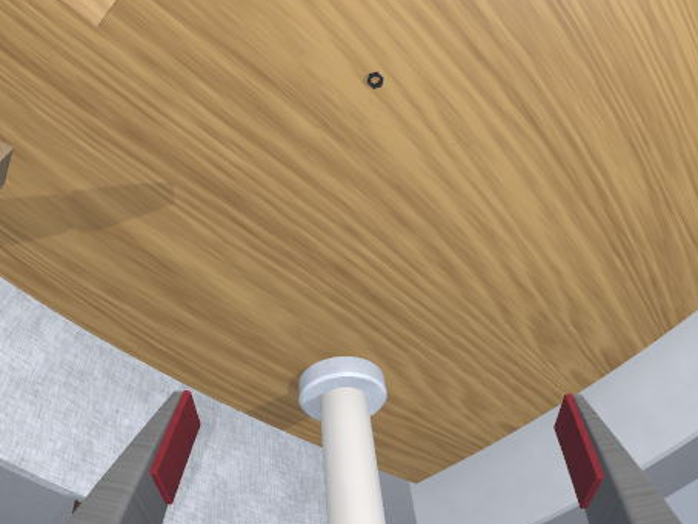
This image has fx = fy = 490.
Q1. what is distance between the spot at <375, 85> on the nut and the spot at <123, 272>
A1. Roughly 10.1 inches

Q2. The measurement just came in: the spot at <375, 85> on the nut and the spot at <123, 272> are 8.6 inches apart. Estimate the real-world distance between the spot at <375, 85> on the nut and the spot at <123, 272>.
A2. 8.6 inches

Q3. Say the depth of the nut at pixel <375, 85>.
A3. Roughly 10.3 inches

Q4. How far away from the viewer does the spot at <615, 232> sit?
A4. Roughly 13.7 inches

